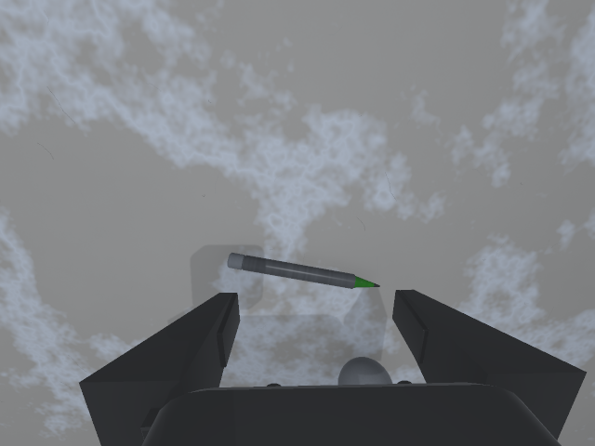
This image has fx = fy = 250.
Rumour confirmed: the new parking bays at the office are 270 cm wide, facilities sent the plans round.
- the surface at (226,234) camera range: 15.1 cm
